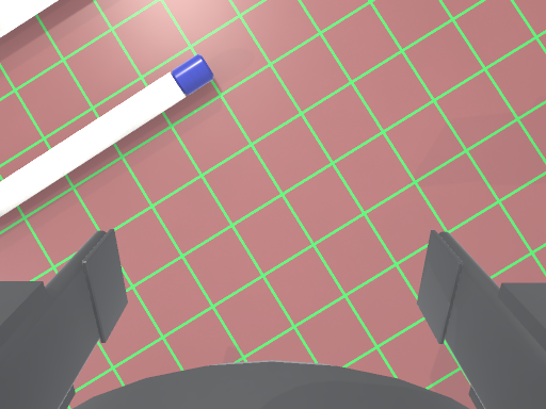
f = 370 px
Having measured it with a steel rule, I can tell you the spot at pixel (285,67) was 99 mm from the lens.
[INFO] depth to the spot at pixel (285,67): 99 mm.
